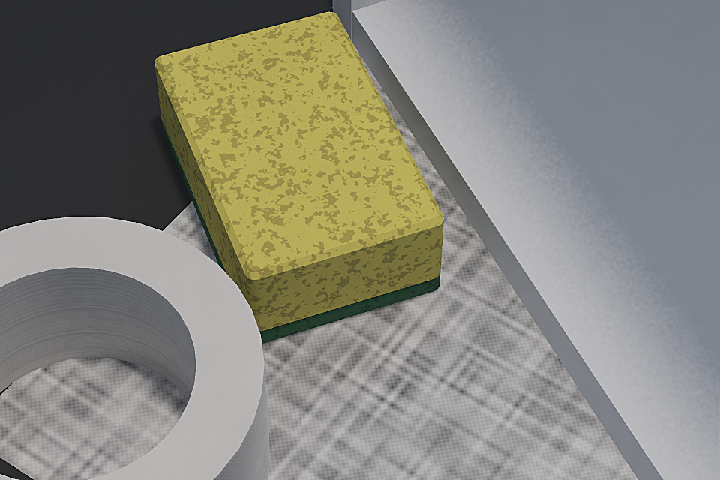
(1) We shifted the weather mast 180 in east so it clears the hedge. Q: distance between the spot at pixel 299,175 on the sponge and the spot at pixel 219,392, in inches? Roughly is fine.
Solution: About 4 in.
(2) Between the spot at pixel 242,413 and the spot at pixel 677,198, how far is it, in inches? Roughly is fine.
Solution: About 7 in.
